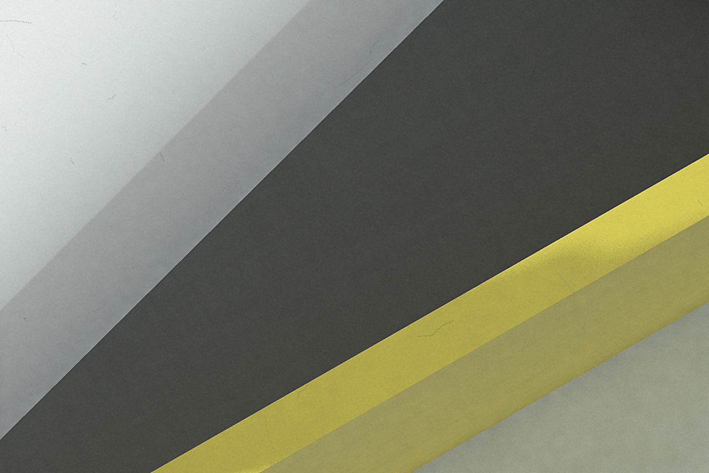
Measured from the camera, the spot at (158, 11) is 50.8 cm away.
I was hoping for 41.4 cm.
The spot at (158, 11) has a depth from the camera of 50.8 cm.
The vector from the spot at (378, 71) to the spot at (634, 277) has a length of 14.2 cm.
